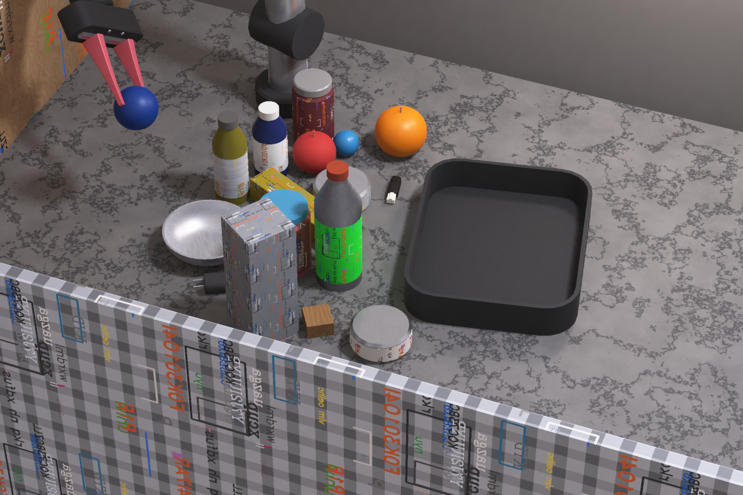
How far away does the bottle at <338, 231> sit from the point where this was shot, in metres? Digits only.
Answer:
2.76
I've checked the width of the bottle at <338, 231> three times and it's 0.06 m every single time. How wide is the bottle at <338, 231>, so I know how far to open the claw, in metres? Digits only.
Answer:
0.06
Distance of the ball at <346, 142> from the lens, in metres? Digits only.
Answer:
2.81
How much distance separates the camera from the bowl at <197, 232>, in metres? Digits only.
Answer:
2.7
